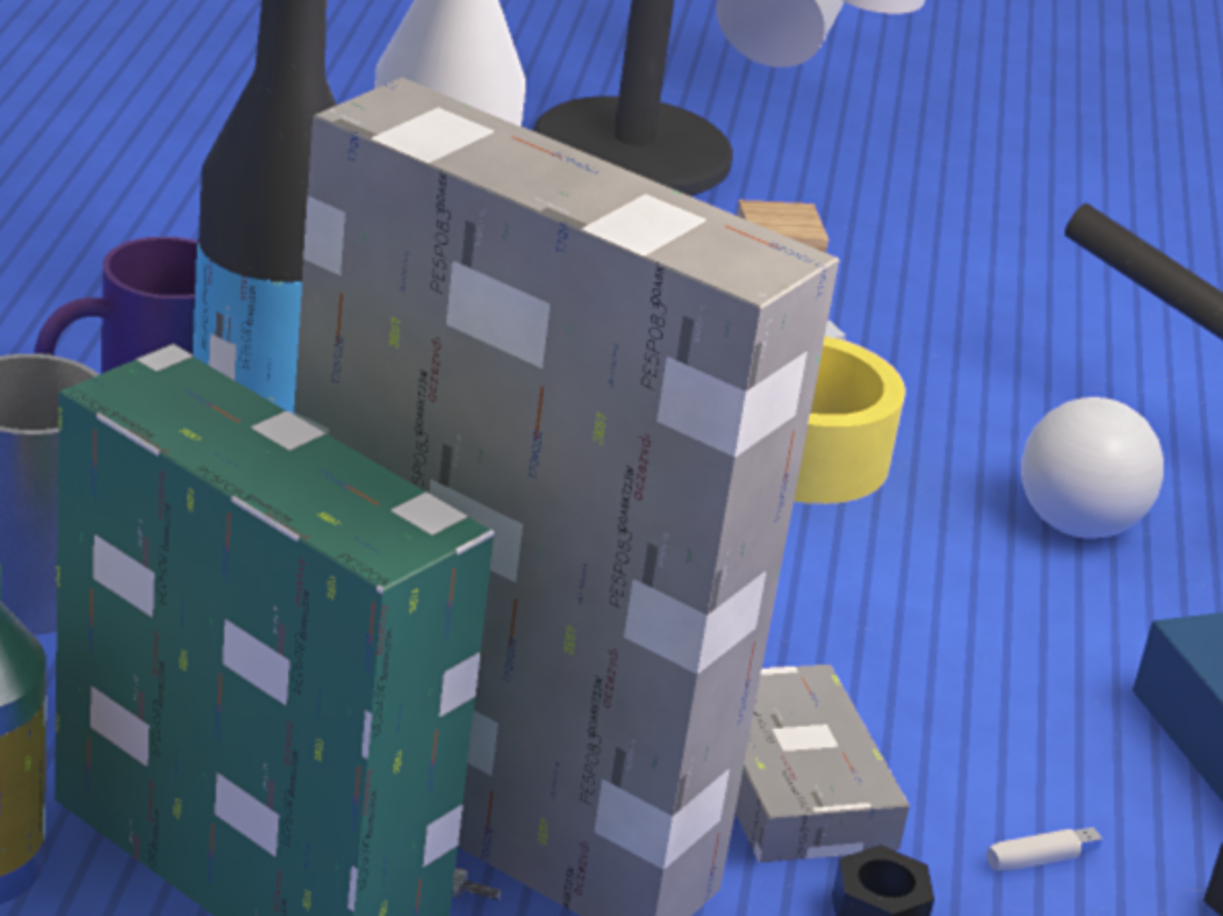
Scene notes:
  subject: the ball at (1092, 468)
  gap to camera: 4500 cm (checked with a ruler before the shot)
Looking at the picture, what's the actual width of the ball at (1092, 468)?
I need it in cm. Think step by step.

4500 cm can't be right, so I'll go by the picture.
Depth ≈ 139.1 cm
Opposite edges: (1022, 467), (1162, 467)
Span in the image = 1162 - 1022 = 140 px
Focal length ≈ 2690 px
Physical span = depth * span in the image / focal length = 139.1 * 140 / 2690 = 7.2 cm
